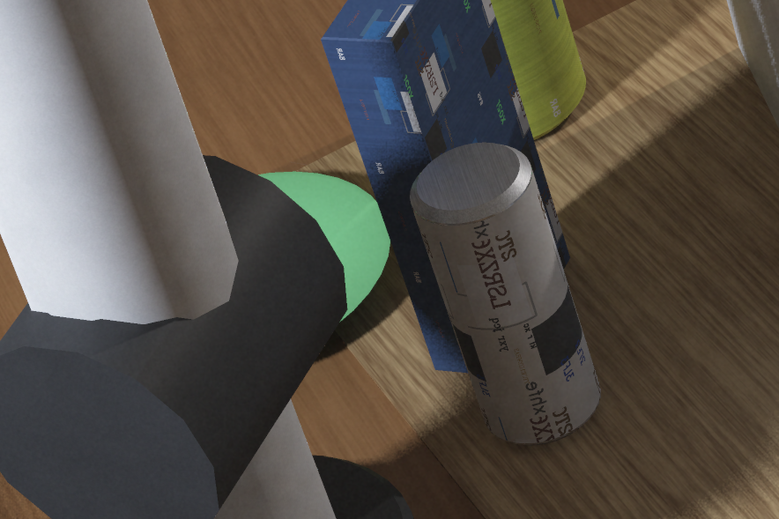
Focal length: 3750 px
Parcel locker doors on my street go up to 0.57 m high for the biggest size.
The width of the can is 0.05 m.
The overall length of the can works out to 0.14 m.
